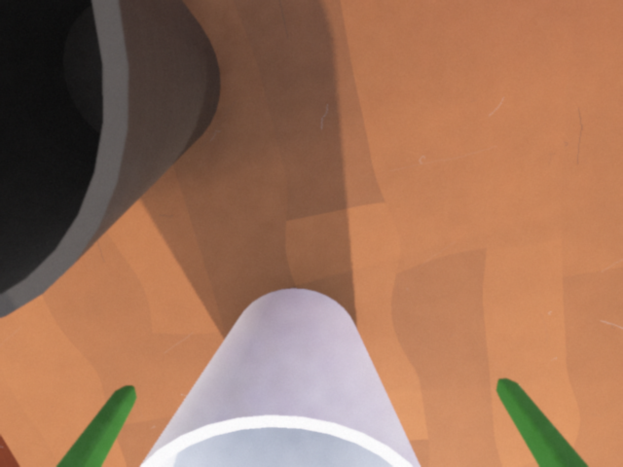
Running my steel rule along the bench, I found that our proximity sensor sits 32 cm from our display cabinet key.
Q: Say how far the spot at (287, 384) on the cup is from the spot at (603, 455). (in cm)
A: That's roughly 19.7 cm.
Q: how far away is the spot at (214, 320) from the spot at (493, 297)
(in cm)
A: Just about 12.2 cm.
